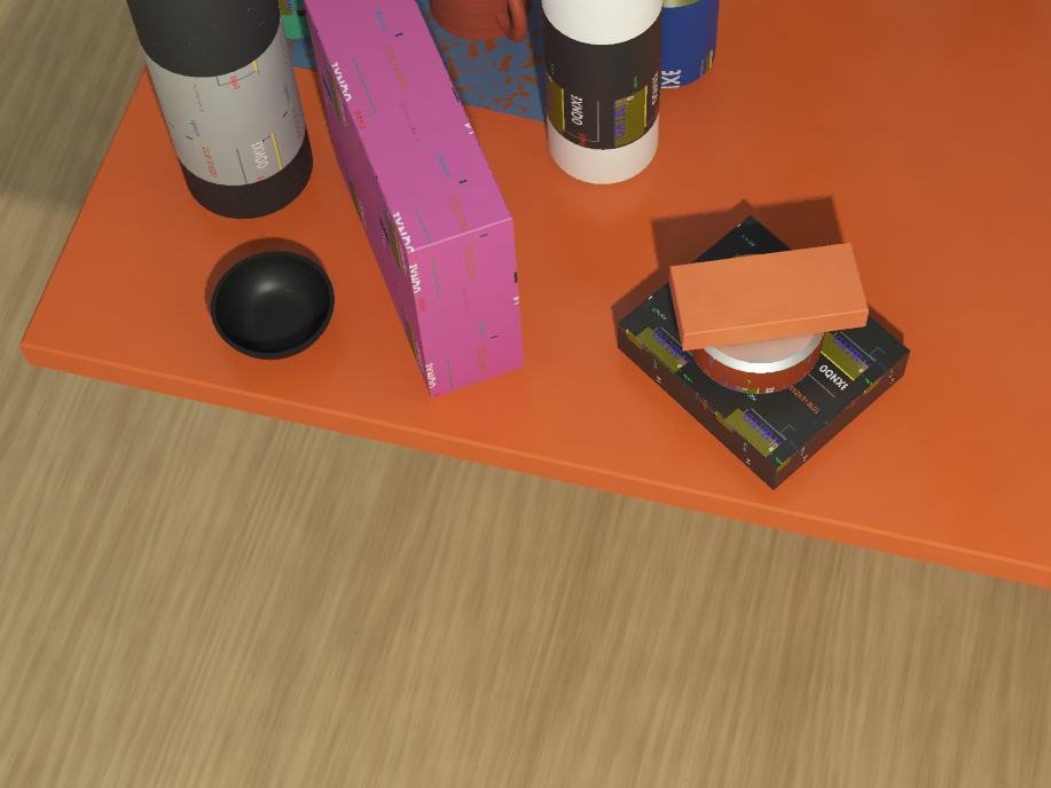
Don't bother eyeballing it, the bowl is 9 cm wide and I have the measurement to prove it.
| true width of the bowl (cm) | 9 |
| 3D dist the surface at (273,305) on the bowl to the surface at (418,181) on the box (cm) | 23 |
